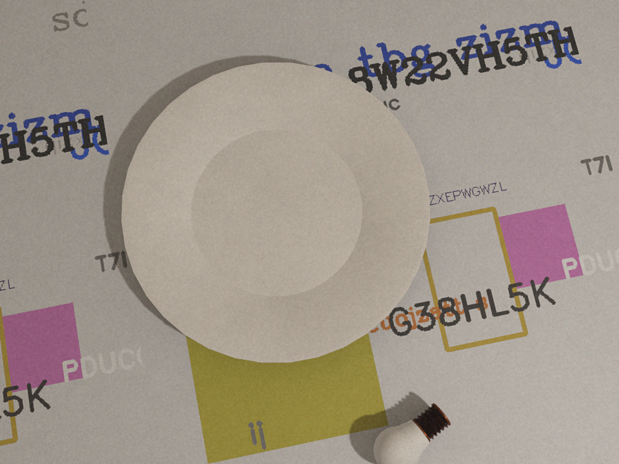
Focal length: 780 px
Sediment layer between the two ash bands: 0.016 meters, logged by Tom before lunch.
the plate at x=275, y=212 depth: 0.502 meters
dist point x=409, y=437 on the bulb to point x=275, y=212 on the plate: 0.162 meters
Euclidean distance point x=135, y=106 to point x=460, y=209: 0.225 meters
